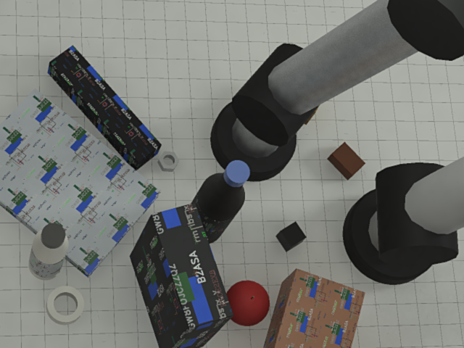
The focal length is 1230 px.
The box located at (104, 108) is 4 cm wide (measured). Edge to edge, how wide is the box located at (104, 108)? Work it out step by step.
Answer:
Real size = 4.0 cm (your figure)
So the width is 4.0 cm.
